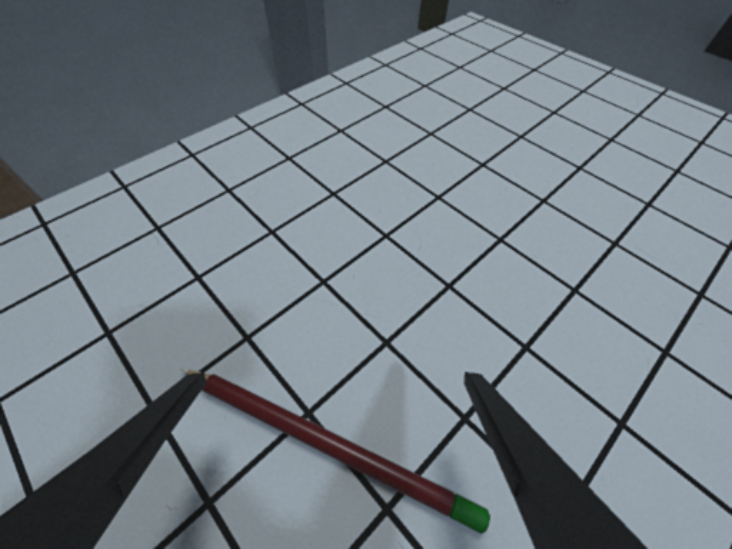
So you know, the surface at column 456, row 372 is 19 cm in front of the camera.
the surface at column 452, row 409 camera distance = 17.9 cm
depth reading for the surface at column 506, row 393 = 18.4 cm
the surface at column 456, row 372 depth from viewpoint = 19 cm
